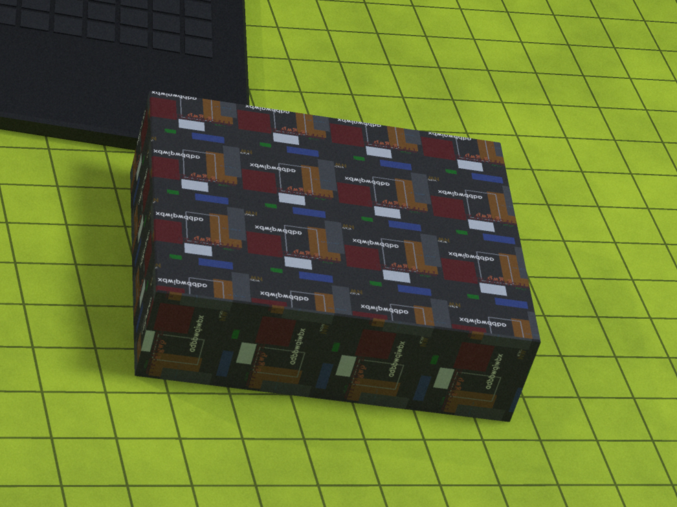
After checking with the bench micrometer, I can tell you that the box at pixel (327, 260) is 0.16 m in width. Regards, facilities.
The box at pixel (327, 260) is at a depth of 0.97 m.
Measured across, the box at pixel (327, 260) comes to 0.16 m.
